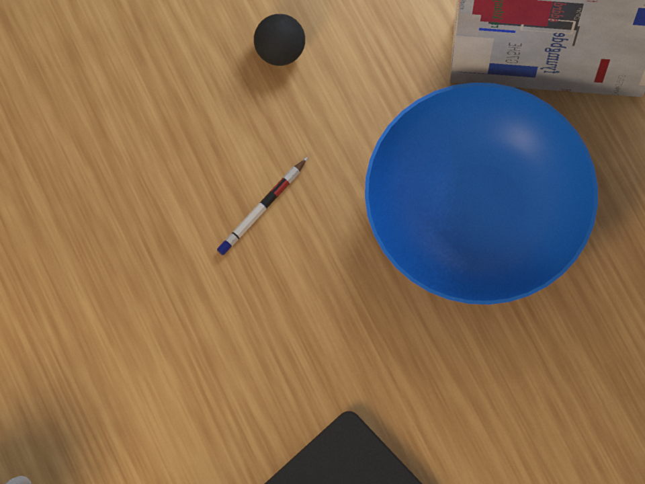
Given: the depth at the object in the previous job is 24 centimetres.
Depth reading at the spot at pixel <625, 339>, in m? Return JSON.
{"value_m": 1.57}

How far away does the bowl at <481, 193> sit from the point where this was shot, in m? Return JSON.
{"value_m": 1.6}

